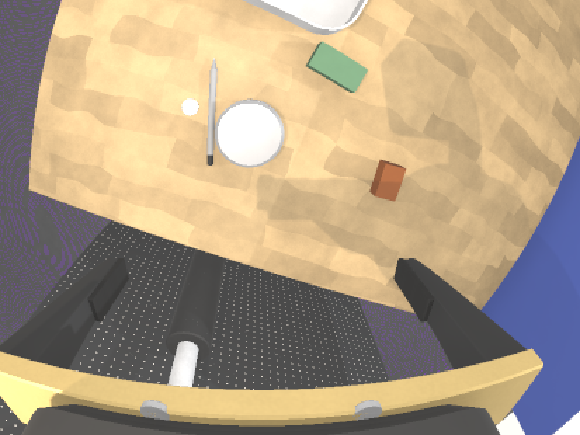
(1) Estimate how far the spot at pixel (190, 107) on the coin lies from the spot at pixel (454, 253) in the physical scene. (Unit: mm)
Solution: about 499 mm
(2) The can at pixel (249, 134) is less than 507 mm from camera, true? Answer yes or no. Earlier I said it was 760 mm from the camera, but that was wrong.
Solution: yes
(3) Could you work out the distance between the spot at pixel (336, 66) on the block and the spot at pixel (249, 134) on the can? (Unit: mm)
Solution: about 136 mm
